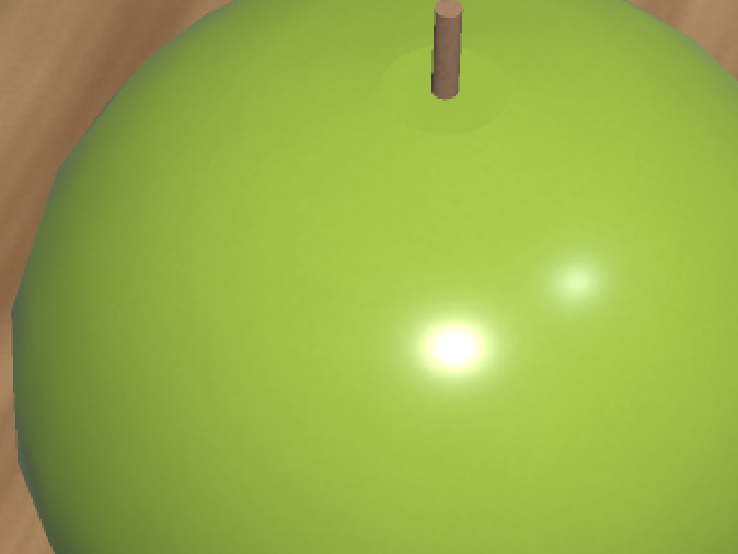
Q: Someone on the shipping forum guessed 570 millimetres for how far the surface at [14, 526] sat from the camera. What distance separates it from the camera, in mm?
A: 448 millimetres
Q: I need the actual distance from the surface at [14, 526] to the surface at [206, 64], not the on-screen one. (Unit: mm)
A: 73 millimetres
